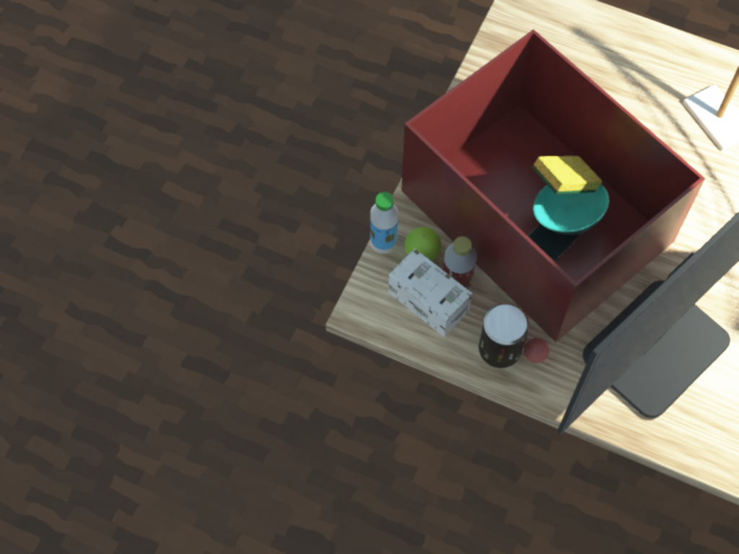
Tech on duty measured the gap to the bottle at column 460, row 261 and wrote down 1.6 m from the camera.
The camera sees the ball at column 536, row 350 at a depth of 1.6 m.
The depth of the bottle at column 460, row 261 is 1.6 m.
